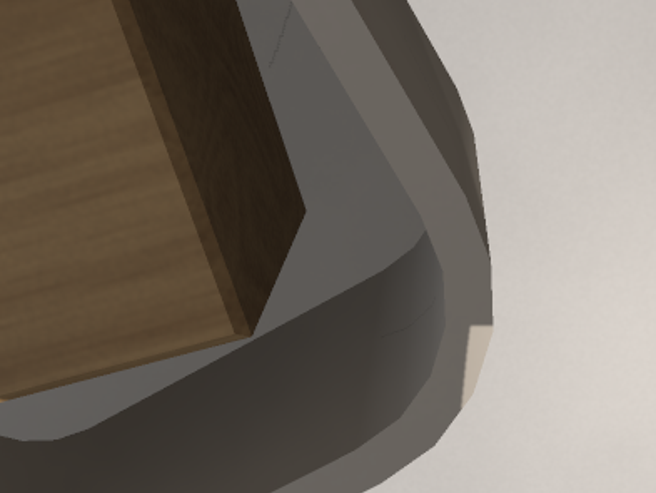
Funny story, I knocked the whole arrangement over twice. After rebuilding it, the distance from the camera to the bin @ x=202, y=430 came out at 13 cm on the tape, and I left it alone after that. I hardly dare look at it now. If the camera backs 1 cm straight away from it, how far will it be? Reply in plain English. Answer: Going by the figure you gave, it's 14 cm.
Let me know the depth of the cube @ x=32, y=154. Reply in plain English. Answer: 9.8 cm.
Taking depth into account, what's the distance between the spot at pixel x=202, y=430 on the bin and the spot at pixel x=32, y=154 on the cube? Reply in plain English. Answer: 4.6 cm
